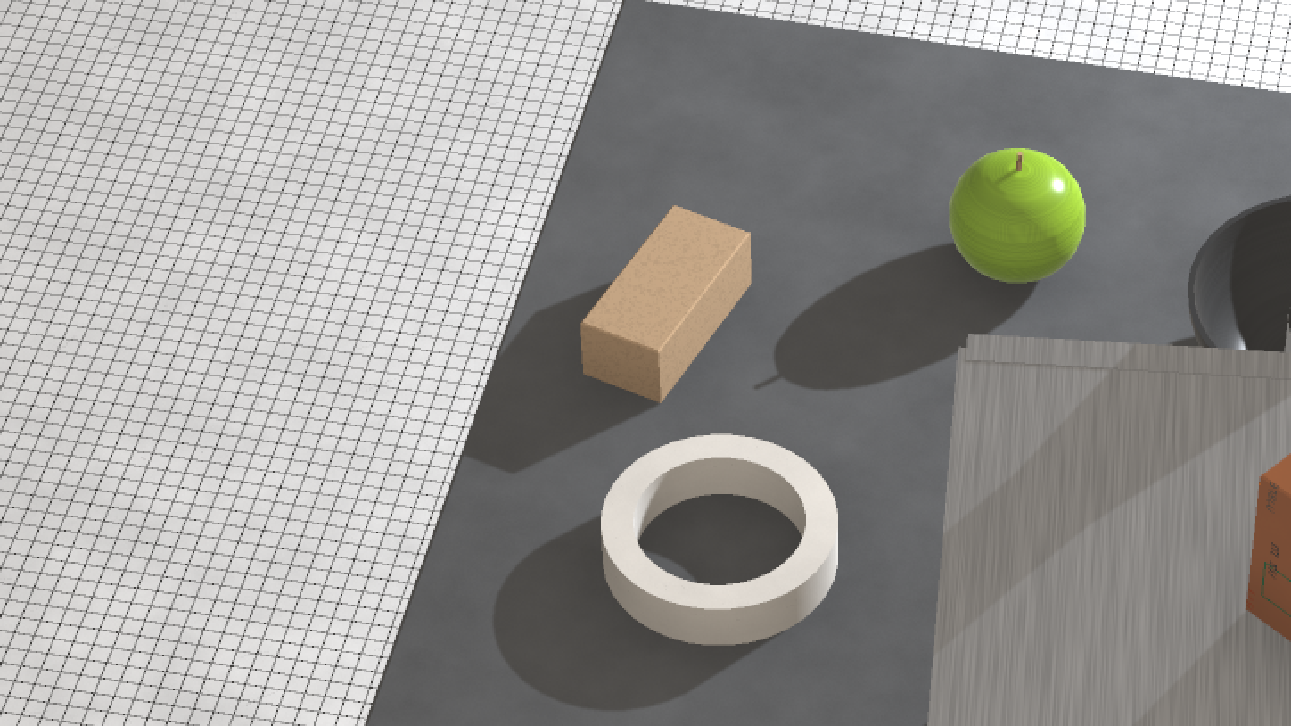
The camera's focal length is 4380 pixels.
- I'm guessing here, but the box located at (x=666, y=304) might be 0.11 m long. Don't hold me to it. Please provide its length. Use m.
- 0.09 m
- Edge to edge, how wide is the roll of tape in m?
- 0.1 m
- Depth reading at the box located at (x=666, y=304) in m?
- 2.01 m
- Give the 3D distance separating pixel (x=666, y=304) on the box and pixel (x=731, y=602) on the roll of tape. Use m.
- 0.18 m
